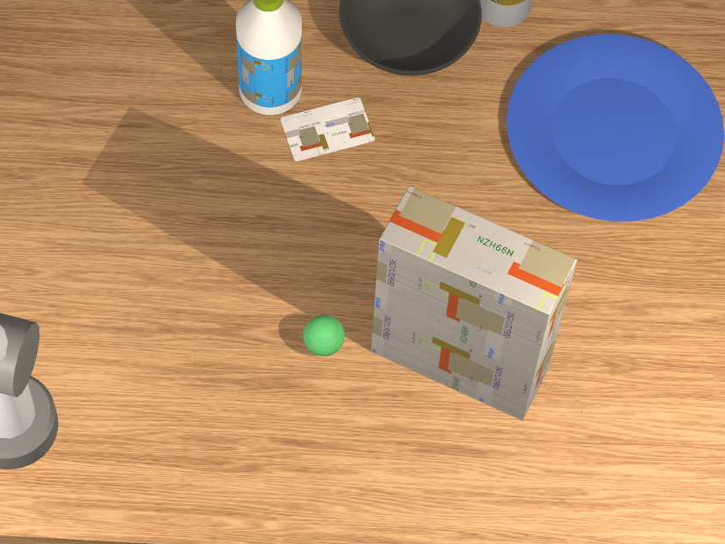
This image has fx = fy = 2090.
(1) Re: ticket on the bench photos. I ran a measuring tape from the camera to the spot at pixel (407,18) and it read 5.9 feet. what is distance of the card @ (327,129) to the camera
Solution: Around 5.7 feet.
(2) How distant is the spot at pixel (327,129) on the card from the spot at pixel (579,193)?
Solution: Around 0.7 feet.
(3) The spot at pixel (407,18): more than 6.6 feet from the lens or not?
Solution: No.
